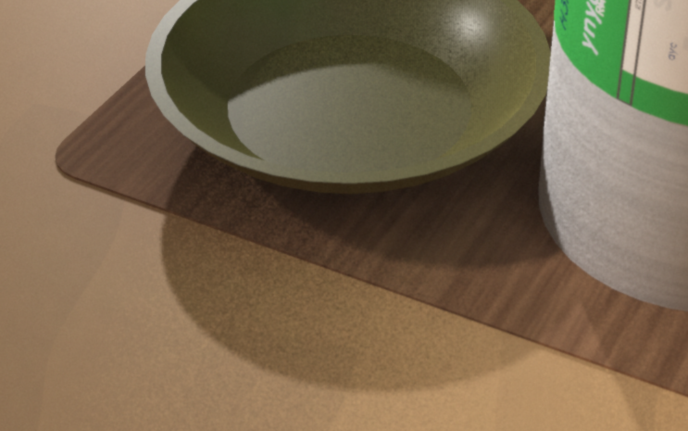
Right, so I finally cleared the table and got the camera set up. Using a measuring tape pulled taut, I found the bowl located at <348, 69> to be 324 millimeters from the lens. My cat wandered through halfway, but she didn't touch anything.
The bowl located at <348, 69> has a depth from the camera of 324 millimeters.
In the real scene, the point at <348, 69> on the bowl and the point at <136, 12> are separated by 55 millimeters, point to point.
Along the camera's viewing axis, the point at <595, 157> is 266 millimeters out.
